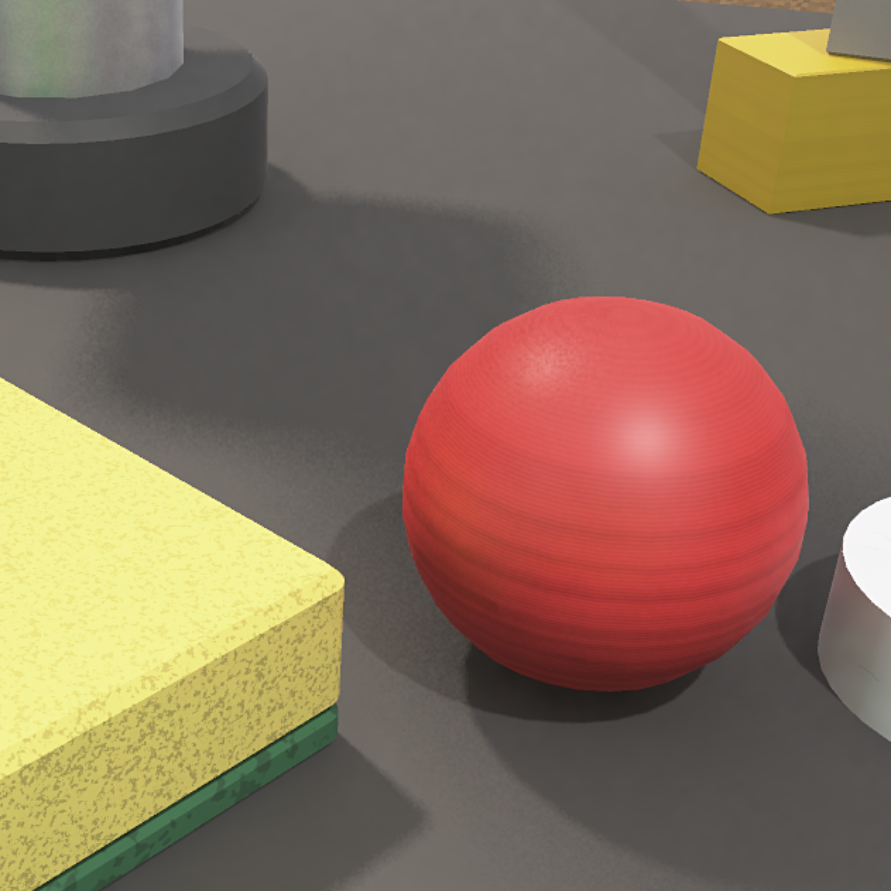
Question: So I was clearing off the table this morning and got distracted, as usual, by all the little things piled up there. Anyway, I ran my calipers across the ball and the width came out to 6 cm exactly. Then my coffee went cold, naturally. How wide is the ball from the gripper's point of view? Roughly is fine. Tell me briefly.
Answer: 6 cm wide.

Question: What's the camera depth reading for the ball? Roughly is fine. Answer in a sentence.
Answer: The depth is 22 cm.

